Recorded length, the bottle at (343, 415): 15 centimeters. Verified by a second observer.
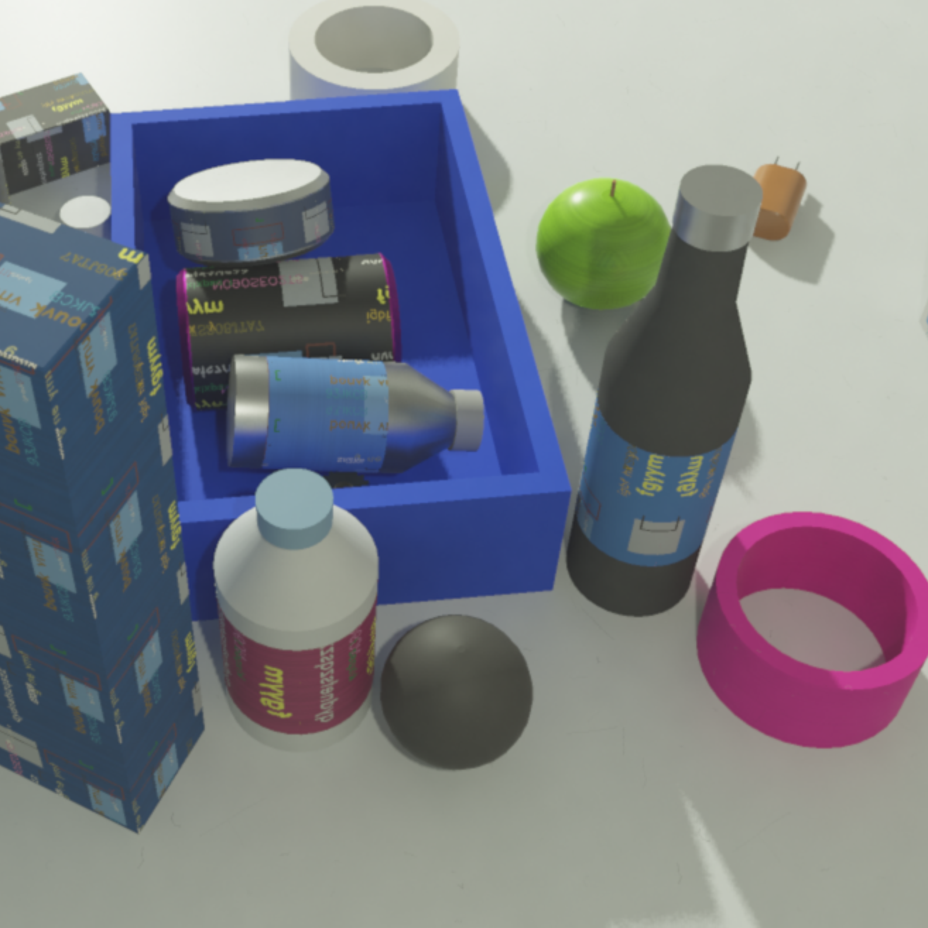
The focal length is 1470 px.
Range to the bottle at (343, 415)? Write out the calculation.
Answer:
Actual span ≈ 15.0 cm, as given
Opposite edges: (228, 410), (483, 421)
Span in pixels = √((483 − 228)² + (421 − 410)²) = 255 px
Depth = focal length × actual span / span in pixels = 1470 × 15.0 / 255 = 86.5 cm
